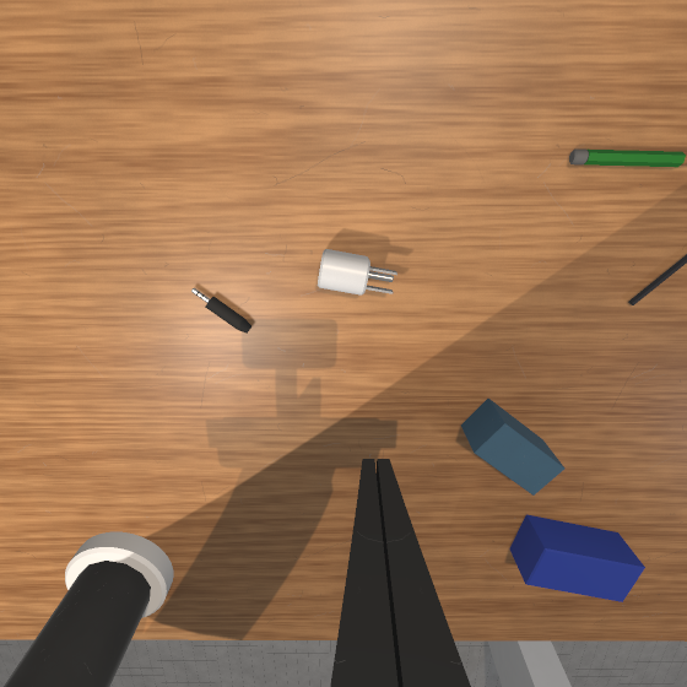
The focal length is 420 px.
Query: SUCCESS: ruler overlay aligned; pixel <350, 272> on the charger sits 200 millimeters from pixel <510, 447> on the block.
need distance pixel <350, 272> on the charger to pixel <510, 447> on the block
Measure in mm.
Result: 200 millimeters
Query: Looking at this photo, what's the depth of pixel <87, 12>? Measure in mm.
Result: 289 millimeters
